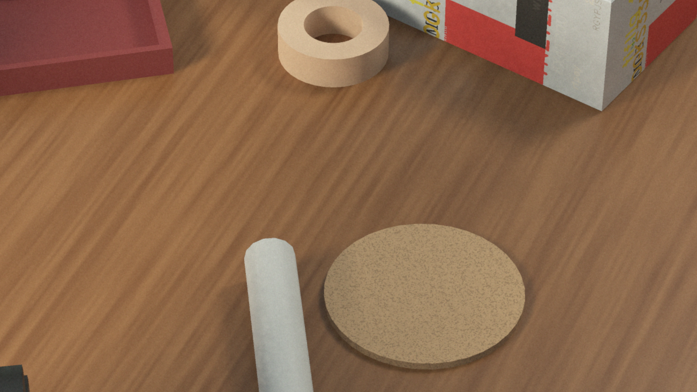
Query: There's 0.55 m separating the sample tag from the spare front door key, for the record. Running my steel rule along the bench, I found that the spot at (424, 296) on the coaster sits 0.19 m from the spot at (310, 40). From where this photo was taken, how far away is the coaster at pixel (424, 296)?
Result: 1.31 m.
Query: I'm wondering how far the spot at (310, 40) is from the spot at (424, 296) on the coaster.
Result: 0.19 m.
